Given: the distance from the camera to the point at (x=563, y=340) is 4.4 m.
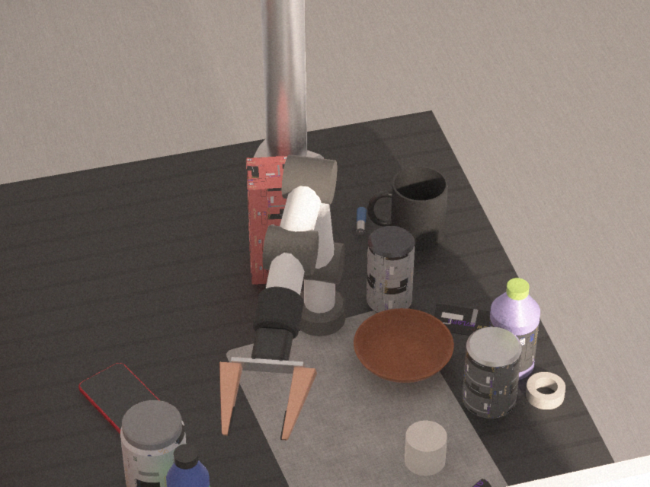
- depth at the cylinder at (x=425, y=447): 2.8 m
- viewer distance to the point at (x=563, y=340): 4.4 m
